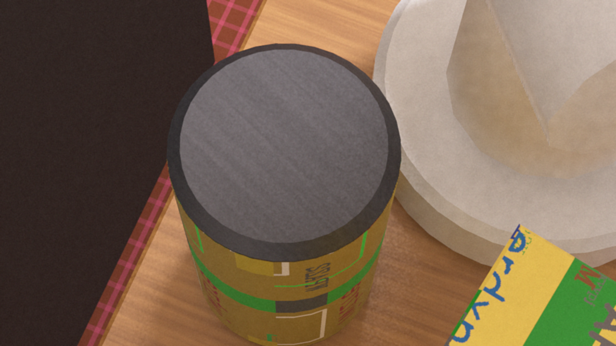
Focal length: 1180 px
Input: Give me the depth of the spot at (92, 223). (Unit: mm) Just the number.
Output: 1120
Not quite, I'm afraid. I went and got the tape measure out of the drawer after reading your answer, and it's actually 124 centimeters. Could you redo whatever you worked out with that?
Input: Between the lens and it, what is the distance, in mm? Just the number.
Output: 1240
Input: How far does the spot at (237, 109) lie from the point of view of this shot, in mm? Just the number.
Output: 365
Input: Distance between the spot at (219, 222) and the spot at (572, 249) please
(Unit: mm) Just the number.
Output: 165
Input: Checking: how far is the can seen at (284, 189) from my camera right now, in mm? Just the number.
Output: 356
